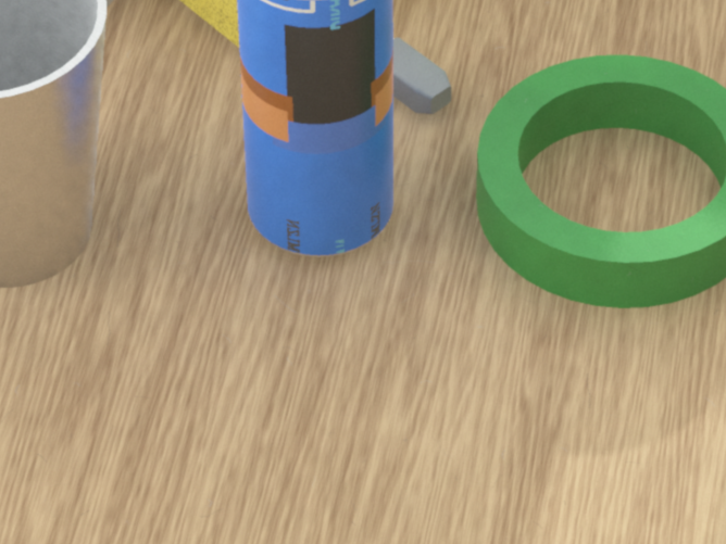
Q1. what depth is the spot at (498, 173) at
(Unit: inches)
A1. Around 45.7 in.

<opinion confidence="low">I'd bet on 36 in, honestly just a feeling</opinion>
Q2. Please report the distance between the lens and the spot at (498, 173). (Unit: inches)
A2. I'd say 45.7 in.

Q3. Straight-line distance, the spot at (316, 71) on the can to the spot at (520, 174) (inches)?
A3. It's about 4.1 in.

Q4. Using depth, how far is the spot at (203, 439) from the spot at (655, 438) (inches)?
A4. I get 6.1 in.

